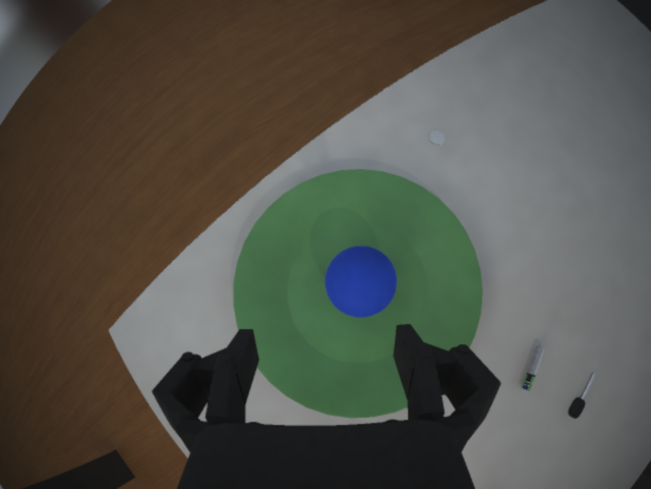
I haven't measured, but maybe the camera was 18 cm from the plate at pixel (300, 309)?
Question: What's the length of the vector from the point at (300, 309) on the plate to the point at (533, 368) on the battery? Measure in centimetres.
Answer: 23.6

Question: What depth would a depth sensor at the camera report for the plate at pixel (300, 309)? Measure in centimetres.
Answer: 25.2

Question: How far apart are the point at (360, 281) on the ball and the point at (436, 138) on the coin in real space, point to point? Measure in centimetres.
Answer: 18.8

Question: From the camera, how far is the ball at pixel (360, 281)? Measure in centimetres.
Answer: 19.6

